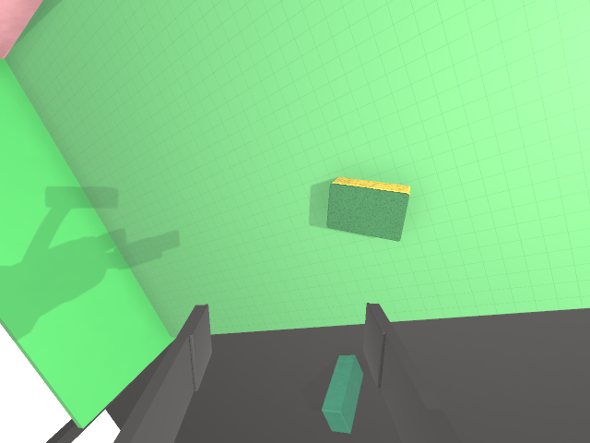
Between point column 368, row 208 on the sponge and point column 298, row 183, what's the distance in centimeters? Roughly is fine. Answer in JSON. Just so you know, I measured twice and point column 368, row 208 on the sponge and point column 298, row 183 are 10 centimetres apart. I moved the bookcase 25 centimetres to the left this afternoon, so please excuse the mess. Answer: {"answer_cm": 10}
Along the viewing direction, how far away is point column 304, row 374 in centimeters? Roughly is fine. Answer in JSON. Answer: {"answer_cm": 165}
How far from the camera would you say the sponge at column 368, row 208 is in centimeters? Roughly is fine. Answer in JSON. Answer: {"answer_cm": 30}
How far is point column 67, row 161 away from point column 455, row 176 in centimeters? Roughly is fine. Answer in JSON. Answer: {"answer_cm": 63}
